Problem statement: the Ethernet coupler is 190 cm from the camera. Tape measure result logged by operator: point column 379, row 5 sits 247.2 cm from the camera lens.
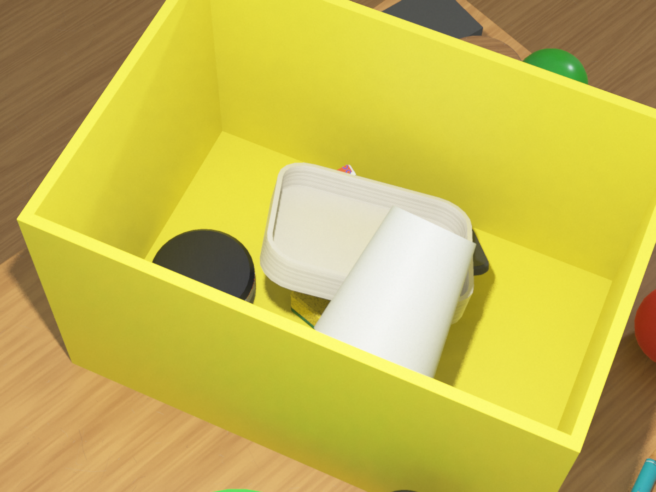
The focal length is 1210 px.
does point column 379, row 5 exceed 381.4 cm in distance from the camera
no

